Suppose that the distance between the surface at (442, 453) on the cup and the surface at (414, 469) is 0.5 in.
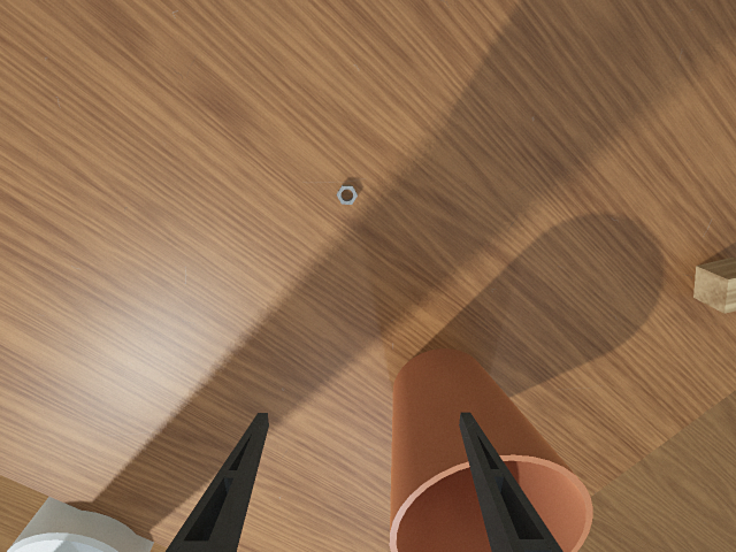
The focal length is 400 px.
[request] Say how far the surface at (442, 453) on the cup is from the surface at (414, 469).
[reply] The stated value is 0.5 in.
